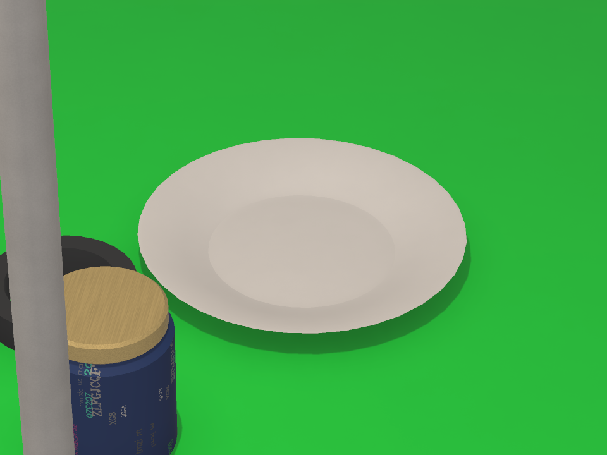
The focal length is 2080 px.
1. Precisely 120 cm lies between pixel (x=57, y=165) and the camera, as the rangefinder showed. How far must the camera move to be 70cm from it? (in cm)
50cm.
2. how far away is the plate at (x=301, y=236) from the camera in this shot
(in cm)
114cm.
